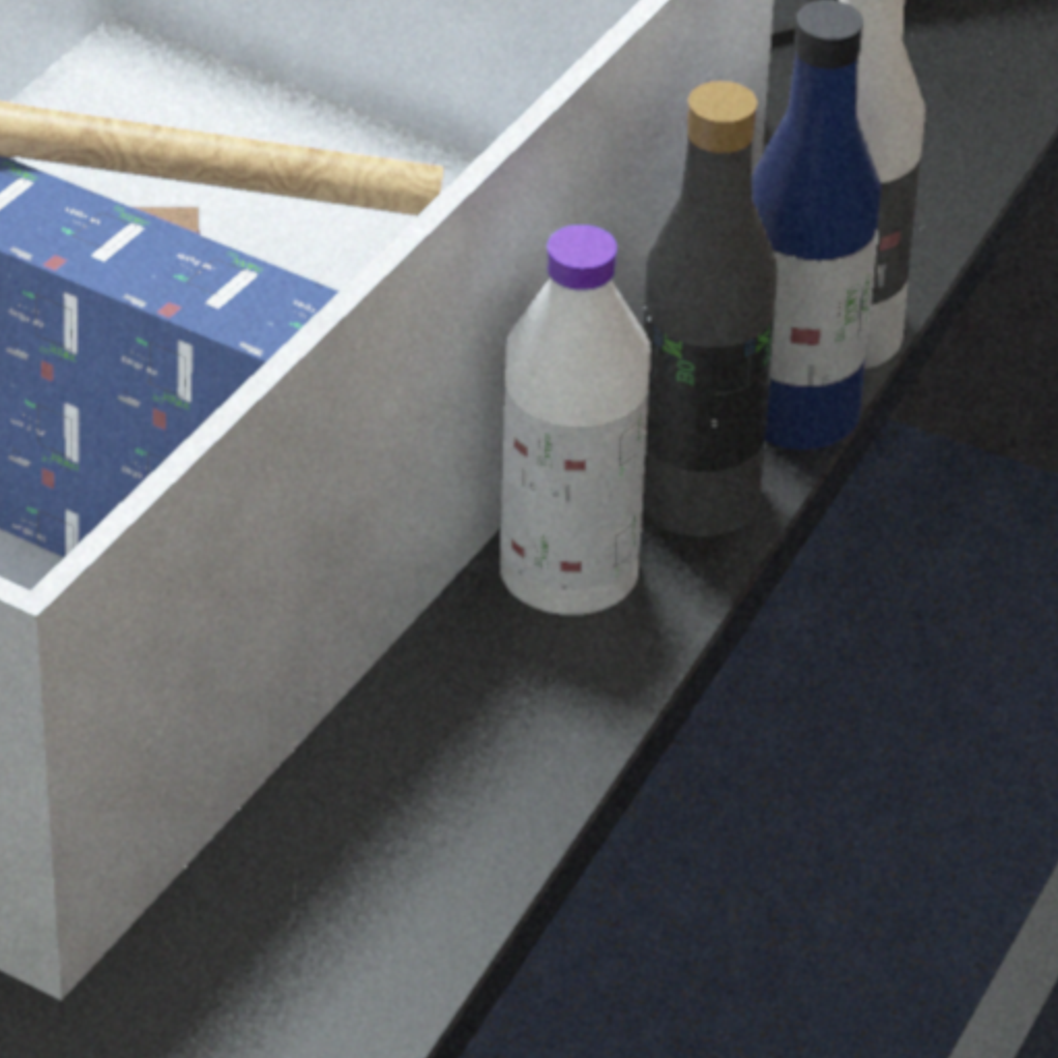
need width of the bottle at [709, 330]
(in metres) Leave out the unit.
0.06
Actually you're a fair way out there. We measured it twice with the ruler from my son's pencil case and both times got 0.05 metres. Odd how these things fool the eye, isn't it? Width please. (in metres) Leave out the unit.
0.05
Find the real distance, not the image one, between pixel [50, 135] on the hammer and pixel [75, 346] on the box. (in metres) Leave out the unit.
0.09
